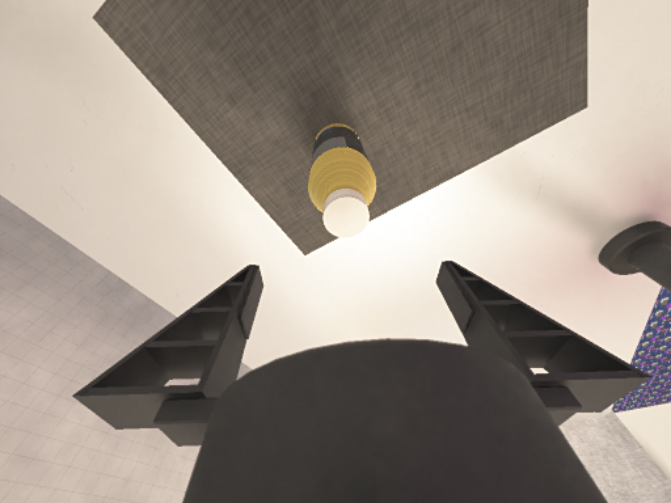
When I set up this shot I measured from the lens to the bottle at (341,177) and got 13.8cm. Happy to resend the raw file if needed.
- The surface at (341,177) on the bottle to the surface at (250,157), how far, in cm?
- 13.4cm
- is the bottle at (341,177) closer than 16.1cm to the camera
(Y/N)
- Y
